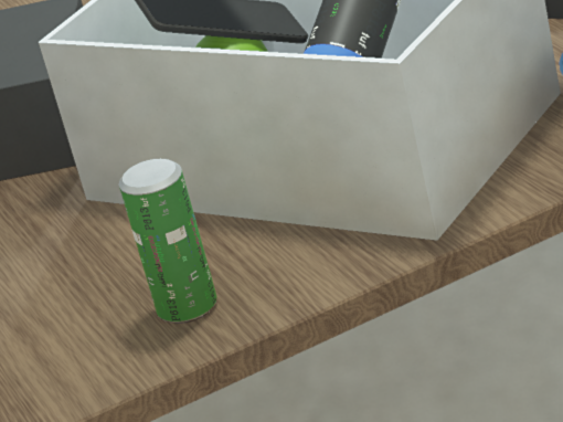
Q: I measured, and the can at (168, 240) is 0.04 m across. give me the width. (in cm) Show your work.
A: True size ≈ 4.0 cm (your figure)
There's nothing to calculate: the width is 4.0 cm.
